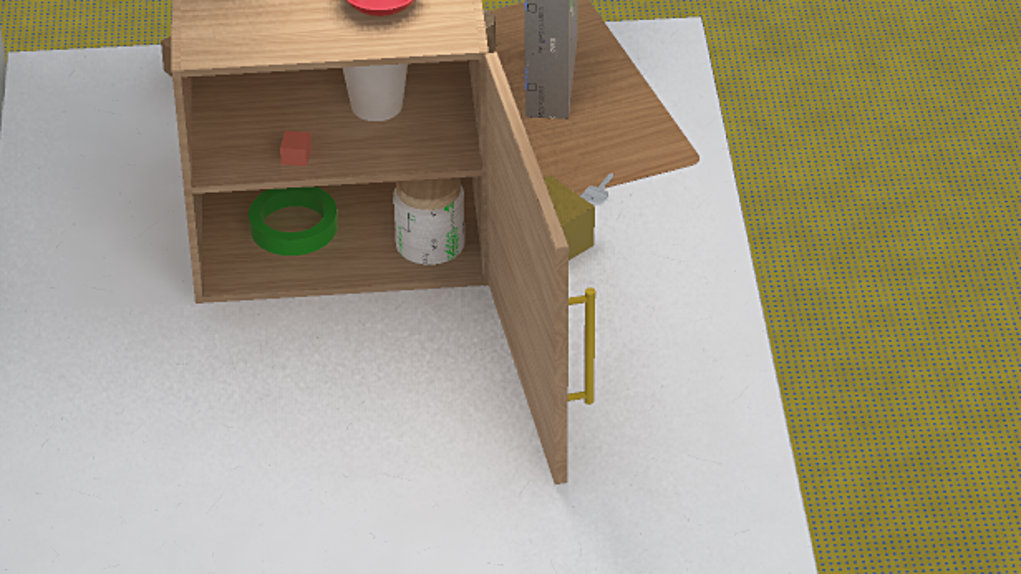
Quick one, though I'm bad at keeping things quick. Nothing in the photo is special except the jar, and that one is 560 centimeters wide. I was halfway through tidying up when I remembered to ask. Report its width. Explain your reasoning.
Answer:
560 centimeters can't be right, so I'll go by the picture.
Distance ~ 339.6 cm
Edges: (395, 222), (462, 220)
Span in the image = sqrt((462 - 395)**2 + (222 - 220)**2) = 67 px
Focal length ~ 2950 px
Physical span = distance * span in the image / focal length = 339.6 * 67 / 2950 = 7.7 cm
